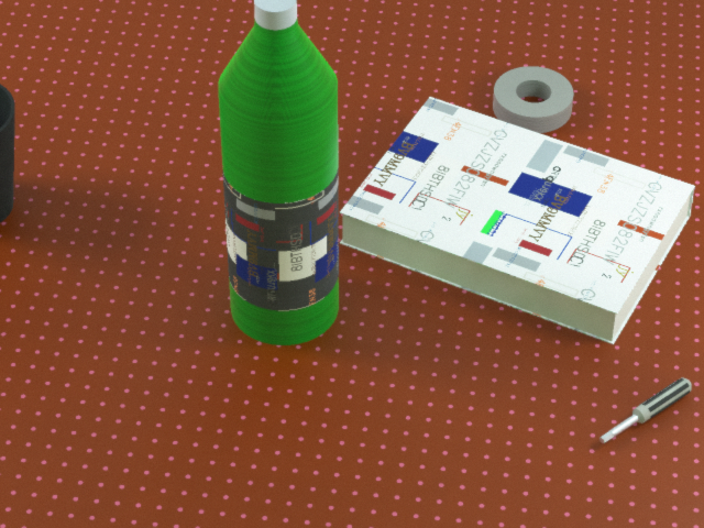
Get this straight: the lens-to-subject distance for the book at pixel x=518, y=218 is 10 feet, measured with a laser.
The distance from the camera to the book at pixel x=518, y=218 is 10 feet.
